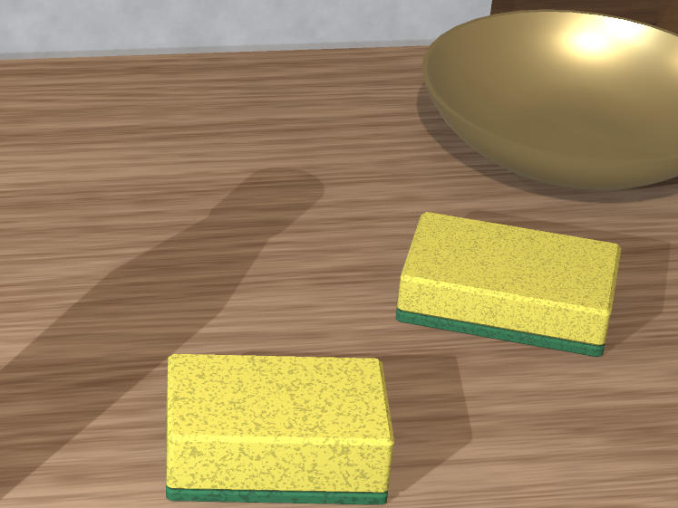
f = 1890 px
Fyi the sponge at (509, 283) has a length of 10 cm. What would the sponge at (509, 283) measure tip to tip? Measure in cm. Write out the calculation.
Physical size = 10.0 cm, as given
Answer: 10.0 cm
